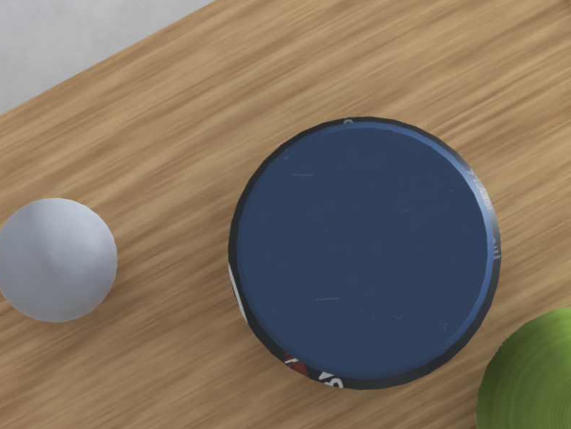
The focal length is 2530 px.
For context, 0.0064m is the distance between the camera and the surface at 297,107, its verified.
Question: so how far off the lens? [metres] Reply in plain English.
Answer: I think there's been a mix-up: it looks like 0.897m, not 0.0064m.

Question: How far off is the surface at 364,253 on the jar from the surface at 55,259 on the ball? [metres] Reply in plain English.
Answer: Around 0.126m, point to point.

